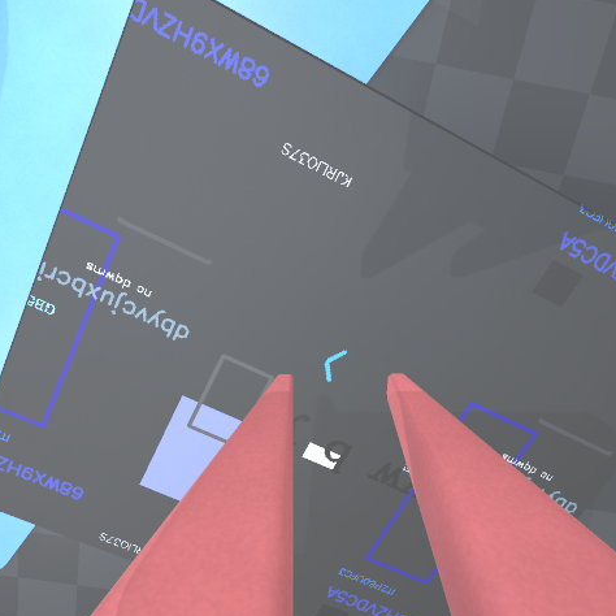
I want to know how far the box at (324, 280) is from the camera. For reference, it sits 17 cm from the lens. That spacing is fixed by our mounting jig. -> 17 cm.
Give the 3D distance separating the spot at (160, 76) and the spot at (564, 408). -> 18.9 cm.
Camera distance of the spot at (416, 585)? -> 21.4 cm.
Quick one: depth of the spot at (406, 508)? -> 20.1 cm.
